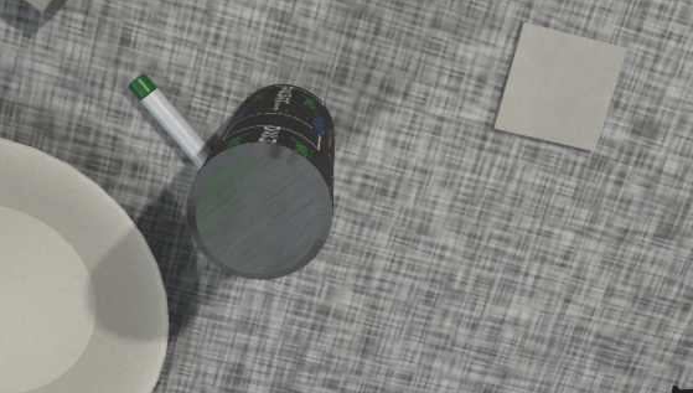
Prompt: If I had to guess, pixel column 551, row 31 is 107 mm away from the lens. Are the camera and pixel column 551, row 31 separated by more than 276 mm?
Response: yep

